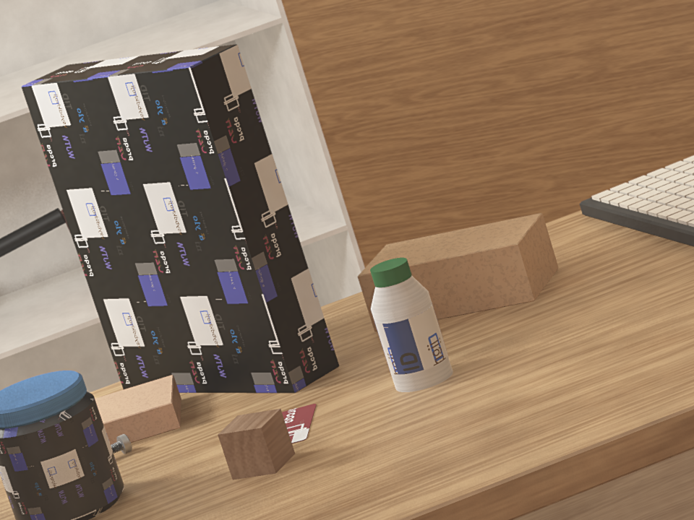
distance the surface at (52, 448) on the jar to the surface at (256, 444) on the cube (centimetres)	15
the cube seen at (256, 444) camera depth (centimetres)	222
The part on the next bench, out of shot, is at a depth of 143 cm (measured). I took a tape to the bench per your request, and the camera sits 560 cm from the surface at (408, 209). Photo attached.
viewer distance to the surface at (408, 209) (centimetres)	560
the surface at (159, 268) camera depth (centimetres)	246
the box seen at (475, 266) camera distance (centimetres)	246
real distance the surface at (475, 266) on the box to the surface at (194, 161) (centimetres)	25
